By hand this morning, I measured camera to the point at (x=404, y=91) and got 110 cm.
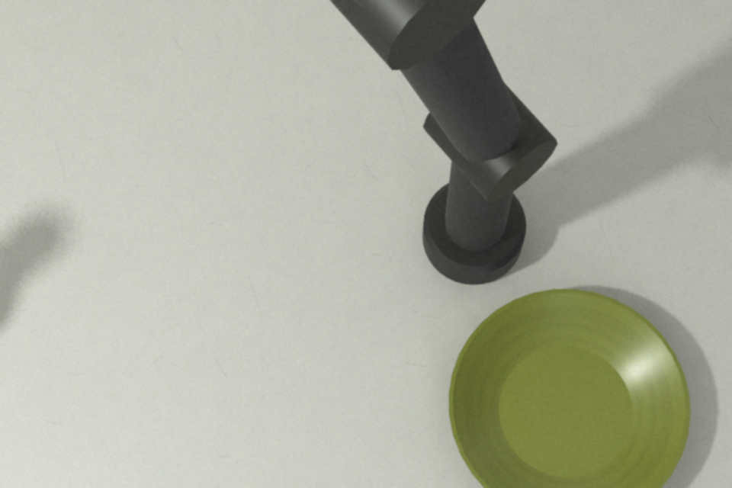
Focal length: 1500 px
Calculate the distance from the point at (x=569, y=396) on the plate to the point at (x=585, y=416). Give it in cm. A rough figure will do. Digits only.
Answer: 2
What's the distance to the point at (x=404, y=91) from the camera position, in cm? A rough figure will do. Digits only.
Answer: 110
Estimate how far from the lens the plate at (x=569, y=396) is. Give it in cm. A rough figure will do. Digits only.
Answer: 102
